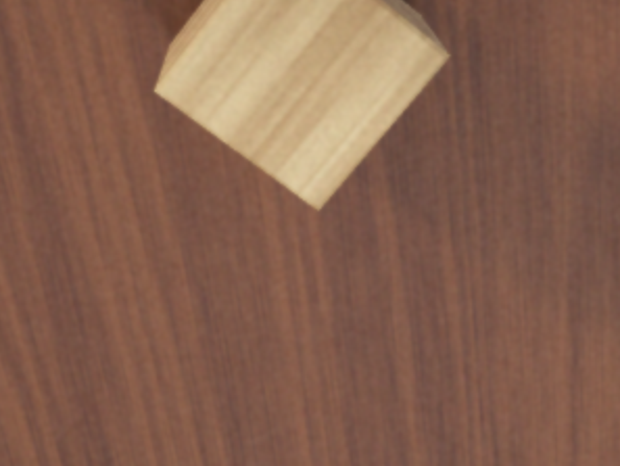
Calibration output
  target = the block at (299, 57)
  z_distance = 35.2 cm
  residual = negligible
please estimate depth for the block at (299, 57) 35.2 cm from the camera.
